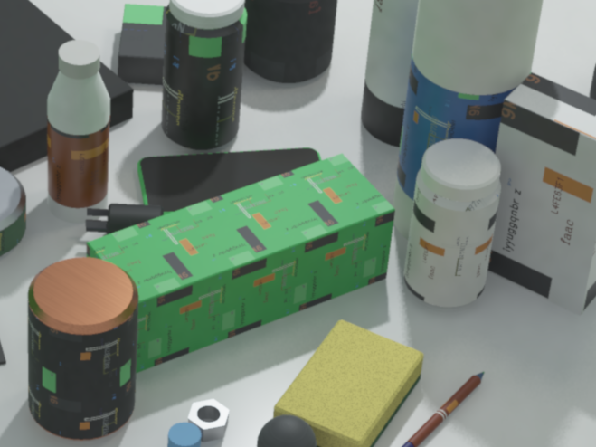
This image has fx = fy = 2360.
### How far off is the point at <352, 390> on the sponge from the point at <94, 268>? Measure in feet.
~0.7 feet

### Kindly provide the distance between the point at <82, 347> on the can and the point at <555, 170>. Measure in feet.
~1.2 feet

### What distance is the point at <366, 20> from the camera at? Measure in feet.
~6.6 feet

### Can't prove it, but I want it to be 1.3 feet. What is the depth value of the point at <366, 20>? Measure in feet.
~6.6 feet

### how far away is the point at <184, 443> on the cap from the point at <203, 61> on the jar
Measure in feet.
~1.1 feet

